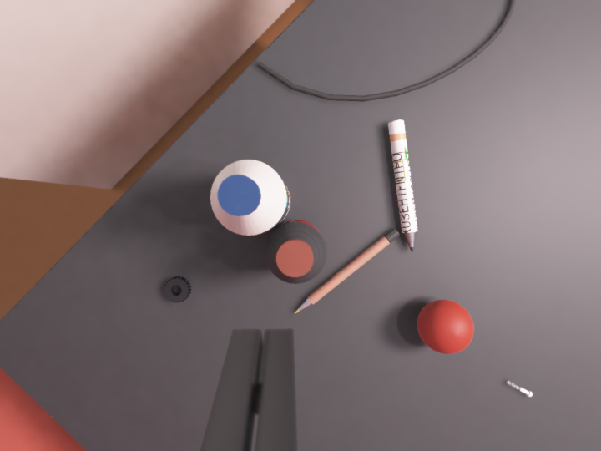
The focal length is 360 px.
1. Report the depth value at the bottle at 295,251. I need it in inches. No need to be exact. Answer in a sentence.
The bottle at 295,251 sits about 11 inches away.
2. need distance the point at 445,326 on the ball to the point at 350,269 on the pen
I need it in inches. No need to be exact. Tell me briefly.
About 4 inches apart.
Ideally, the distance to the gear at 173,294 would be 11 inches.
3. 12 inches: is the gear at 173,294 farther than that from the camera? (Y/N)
Y
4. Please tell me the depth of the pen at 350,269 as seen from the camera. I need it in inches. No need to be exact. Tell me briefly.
Looks like 16 inches.
